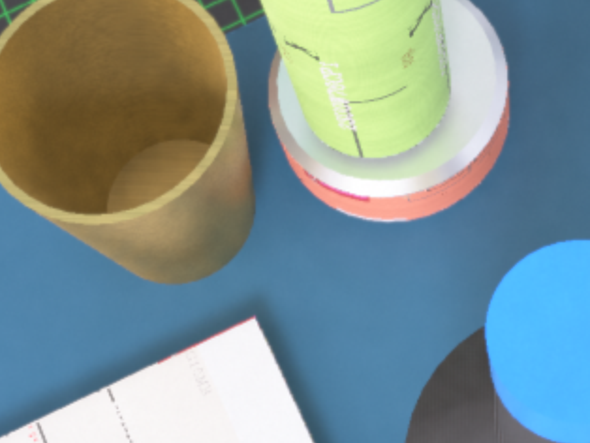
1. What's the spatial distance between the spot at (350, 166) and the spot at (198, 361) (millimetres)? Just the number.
87
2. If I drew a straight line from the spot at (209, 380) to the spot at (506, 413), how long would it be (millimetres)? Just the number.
291
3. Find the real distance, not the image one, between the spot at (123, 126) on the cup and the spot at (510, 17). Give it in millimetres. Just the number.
150
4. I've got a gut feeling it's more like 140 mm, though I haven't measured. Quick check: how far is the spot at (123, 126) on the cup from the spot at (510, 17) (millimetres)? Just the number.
150
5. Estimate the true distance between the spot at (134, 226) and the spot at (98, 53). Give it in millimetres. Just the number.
79
